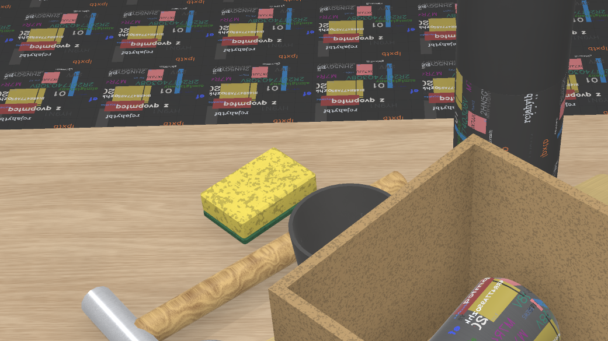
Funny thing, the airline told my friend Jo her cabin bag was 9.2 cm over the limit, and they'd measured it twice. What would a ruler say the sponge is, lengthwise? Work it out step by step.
Distance ≈ 102.6 cm
Opposite edges: (216, 223), (302, 165)
Apparent span = √((302 - 216)² + (223 - 165)²) = 104 px
Focal length ≈ 1190 px
Physical span = distance × apparent span / focal length = 102.6 × 104 / 1190 = 9.0 cm
